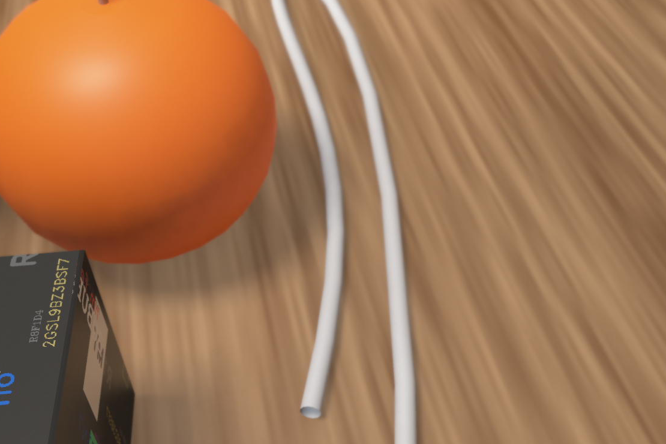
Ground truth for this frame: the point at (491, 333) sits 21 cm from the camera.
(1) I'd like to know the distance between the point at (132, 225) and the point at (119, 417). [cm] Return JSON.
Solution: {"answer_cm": 4.5}
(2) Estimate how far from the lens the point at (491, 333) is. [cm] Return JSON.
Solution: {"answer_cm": 21}
